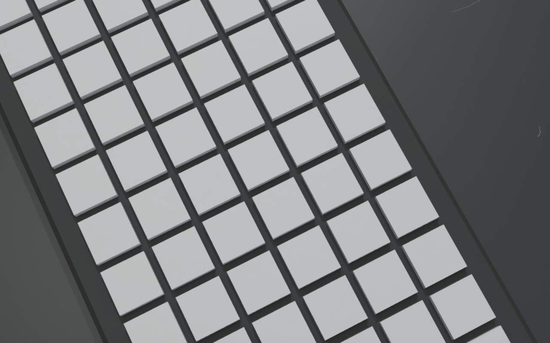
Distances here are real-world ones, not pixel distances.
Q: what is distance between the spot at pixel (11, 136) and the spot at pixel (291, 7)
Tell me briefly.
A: Estimated: 11.1 centimeters.
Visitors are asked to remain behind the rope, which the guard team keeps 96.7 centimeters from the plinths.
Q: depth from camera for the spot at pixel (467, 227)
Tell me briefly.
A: Somewhere near 27.2 centimeters.
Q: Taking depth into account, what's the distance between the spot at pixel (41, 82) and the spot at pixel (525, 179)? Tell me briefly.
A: Just about 17.9 centimeters.
